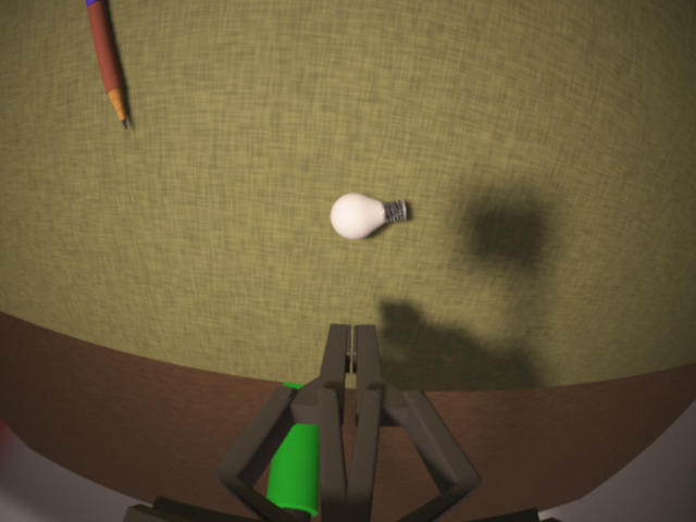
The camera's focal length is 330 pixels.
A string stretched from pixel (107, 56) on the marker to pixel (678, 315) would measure 57.5cm.
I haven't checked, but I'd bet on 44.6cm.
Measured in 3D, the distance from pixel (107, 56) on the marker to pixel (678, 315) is 57.5cm.
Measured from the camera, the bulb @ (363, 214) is 16cm away.
